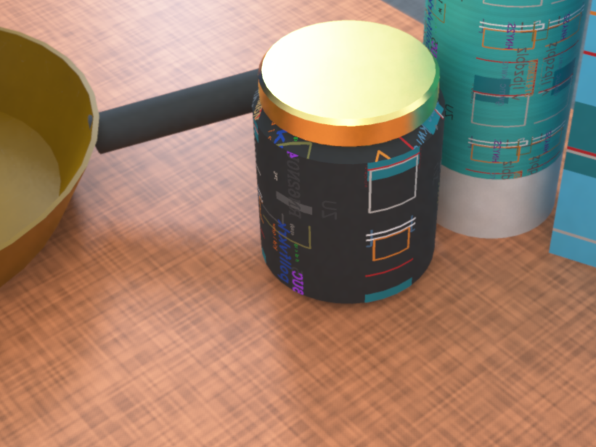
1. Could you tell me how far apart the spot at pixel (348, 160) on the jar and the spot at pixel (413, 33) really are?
Straight line: 27 cm.
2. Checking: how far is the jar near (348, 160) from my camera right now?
It's 48 cm away.
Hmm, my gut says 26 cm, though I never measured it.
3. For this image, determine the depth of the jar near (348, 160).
Somewhere near 48 cm.
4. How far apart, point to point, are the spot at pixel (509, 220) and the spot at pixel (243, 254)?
Roughly 14 cm.
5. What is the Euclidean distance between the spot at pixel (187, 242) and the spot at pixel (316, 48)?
~13 cm
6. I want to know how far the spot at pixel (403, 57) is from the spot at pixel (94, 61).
It comes to 27 cm.
